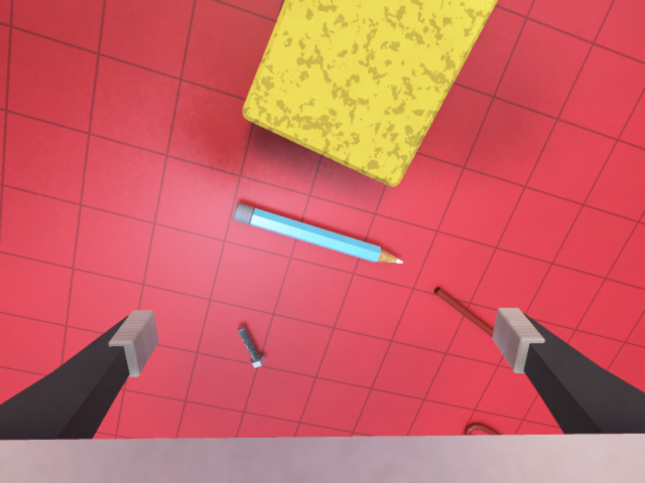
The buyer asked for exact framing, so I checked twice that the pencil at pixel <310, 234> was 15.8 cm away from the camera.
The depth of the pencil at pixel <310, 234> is 15.8 cm.
